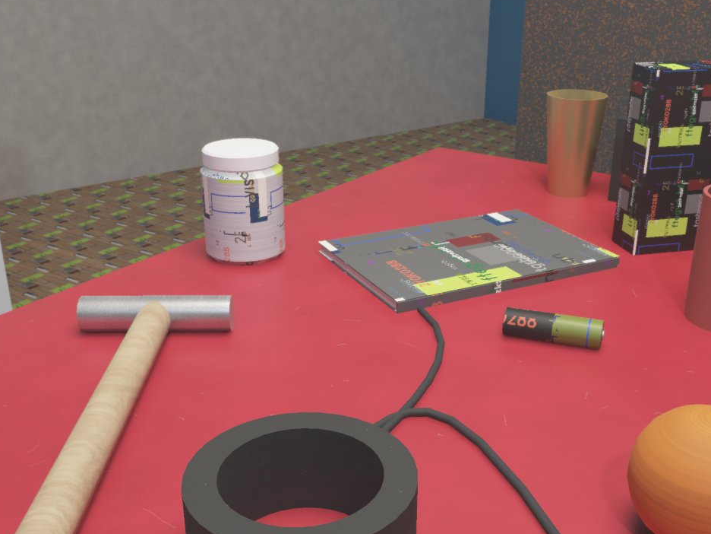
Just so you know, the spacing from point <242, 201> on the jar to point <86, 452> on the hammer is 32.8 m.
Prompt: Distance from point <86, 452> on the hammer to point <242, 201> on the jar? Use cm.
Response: Roughly 32.8 cm. The 32.8 m figure must have the wrong number or unit.

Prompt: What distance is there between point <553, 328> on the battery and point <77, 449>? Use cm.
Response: Roughly 33.1 cm in a straight line.

